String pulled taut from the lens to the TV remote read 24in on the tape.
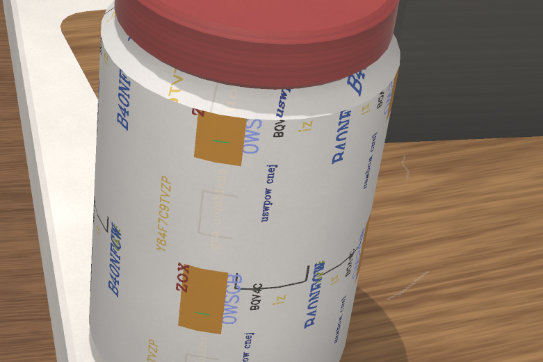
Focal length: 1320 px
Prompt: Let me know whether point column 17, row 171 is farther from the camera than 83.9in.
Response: nope

